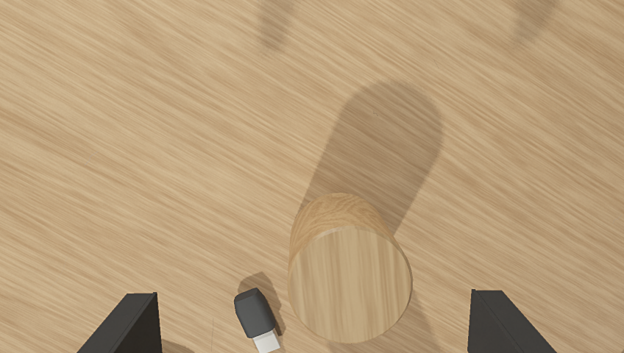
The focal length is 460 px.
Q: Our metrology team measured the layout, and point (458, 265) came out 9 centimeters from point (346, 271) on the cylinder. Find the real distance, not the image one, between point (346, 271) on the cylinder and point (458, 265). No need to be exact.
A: 9 centimeters
